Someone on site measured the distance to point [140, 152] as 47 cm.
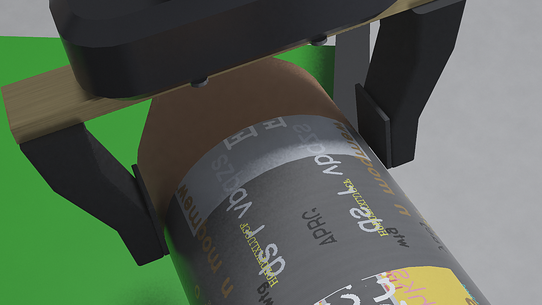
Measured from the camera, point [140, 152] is 47 cm away.
